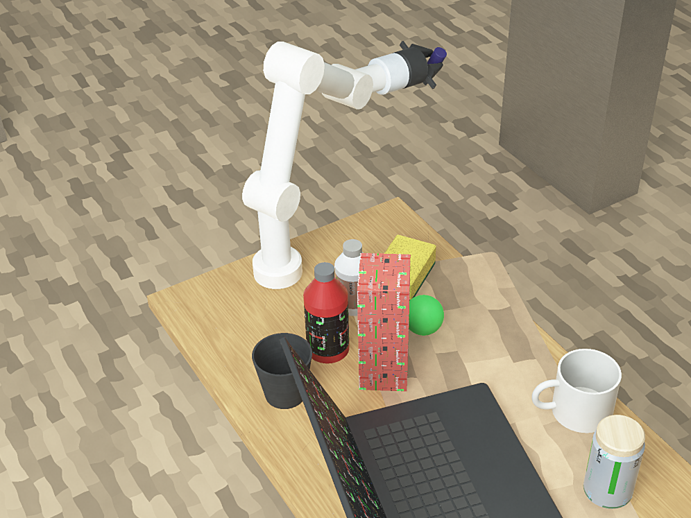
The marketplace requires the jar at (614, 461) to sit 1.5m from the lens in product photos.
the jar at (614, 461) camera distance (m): 1.3
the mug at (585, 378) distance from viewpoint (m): 1.5
